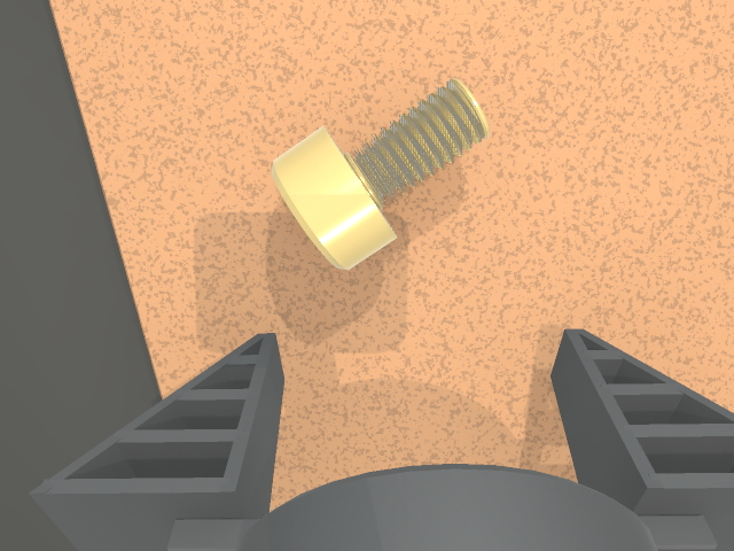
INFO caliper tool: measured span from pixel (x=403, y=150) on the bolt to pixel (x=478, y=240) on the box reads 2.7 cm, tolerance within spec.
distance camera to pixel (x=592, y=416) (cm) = 8.2
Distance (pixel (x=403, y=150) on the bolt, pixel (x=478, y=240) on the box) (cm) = 2.7
